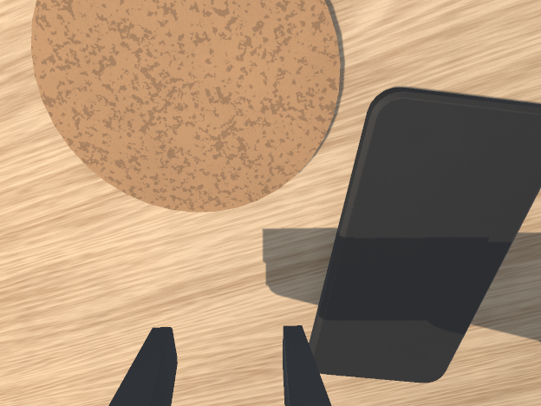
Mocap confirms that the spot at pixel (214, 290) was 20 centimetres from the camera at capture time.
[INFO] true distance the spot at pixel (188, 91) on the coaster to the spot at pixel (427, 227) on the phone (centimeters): 11
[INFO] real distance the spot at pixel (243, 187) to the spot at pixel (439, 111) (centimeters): 8
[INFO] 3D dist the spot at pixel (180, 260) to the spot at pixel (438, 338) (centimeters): 13
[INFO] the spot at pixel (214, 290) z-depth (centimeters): 20
